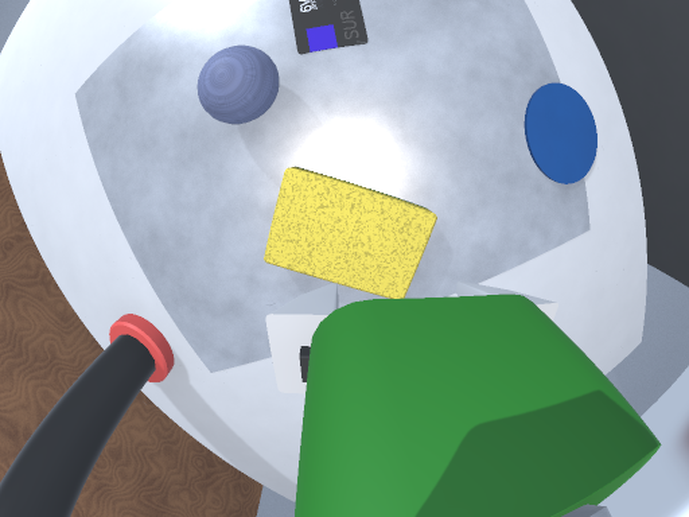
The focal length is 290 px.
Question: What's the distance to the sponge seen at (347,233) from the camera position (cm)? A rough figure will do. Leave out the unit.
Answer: 20

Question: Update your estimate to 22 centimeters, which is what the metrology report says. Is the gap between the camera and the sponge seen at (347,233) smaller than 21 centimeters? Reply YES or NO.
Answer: NO

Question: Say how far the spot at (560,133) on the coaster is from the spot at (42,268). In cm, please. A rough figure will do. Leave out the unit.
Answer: 85

